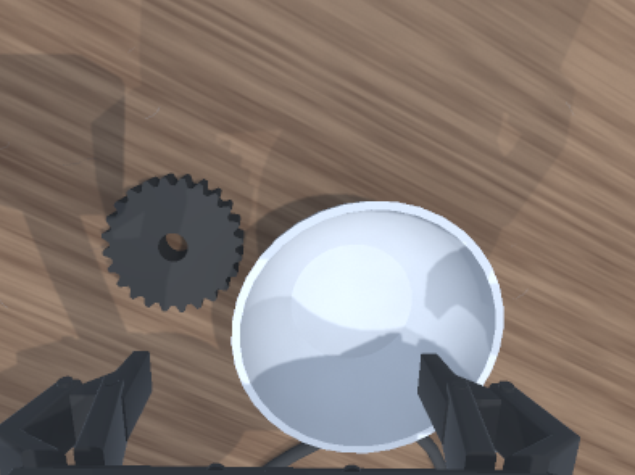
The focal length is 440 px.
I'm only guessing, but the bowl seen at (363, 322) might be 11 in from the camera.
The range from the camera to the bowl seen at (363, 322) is 7.7 in.
